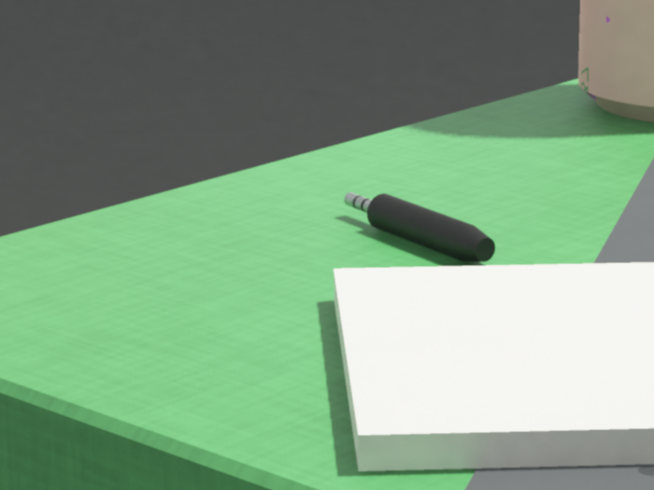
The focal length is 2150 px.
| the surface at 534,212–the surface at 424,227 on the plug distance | 0.046 m |
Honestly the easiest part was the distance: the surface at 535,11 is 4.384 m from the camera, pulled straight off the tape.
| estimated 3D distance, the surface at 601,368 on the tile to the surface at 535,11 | 4.028 m |
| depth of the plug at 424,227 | 0.501 m |
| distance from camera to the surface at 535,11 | 4.384 m |
